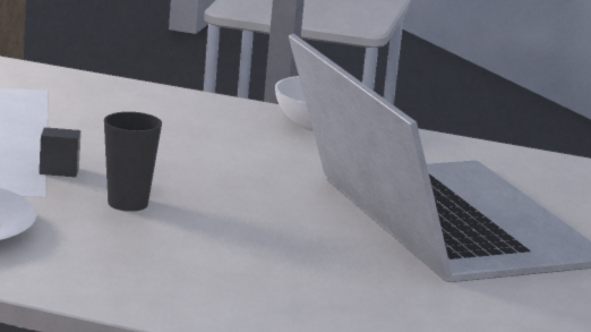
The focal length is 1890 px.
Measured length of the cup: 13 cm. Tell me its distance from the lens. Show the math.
True span ≈ 13.0 cm (from the question)
Endpoints: (133, 112), (133, 211)
Span in pixels = 211 − 112 = 99 px
Distance from the camera = focal length × true span / span in pixels = 1890 × 13.0 / 99 = 248.2 cm
